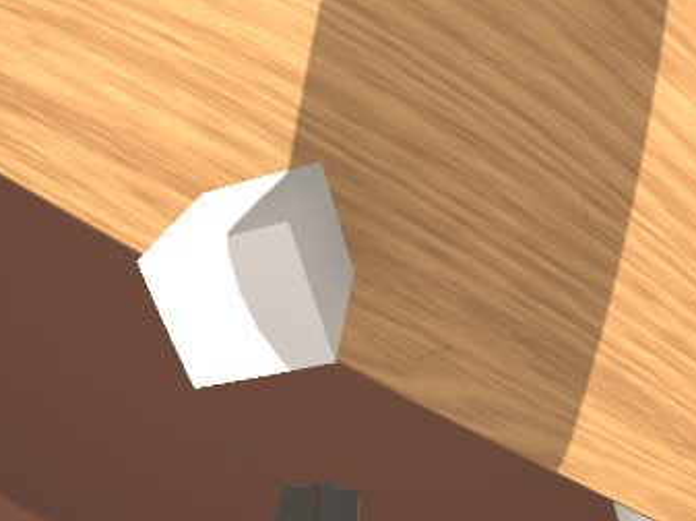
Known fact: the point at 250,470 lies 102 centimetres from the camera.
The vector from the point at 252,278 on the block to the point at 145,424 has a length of 102 centimetres.
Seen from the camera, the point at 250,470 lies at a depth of 102 centimetres.
